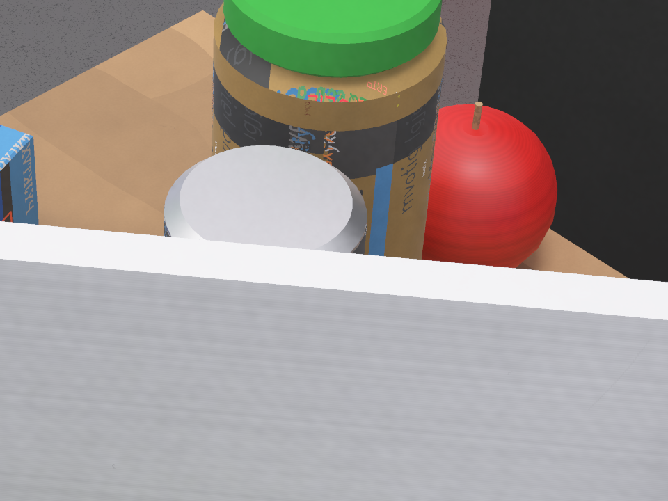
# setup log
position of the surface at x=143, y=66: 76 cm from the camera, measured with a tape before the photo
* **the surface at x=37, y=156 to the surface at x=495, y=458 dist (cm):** 31.2
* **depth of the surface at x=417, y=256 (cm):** 60.1
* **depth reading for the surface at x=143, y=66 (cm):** 76
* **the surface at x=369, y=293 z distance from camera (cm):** 42.1
